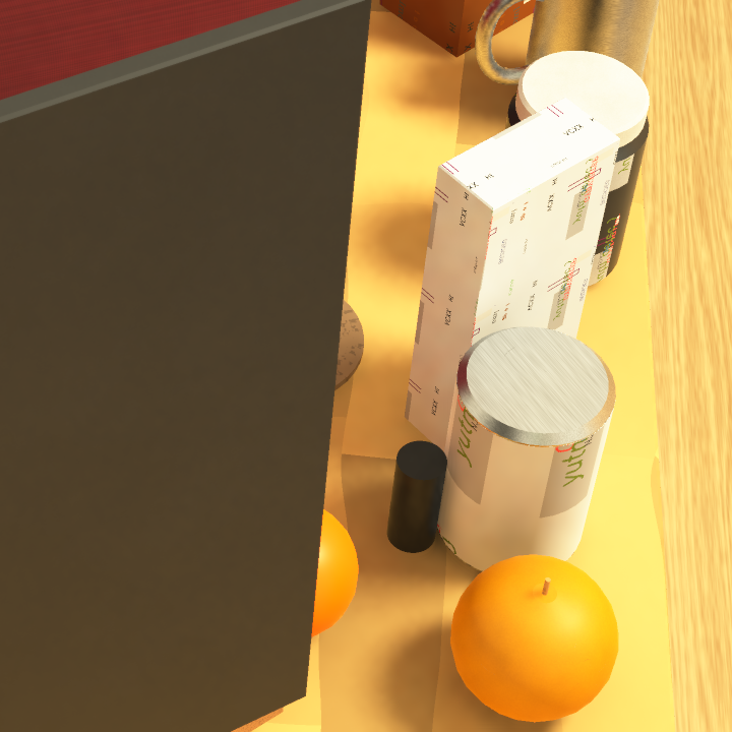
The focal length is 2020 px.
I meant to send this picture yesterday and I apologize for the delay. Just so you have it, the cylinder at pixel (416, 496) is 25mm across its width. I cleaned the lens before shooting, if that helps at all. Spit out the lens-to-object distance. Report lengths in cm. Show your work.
Actual size ≈ 2.5 cm (from the question)
Edges: (392, 493), (440, 500)
Apparent size = √((440 − 392)² + (500 − 493)²) = 49 px
Depth = focal length × actual size / apparent size = 2020 × 2.5 / 49 = 103.1 cm
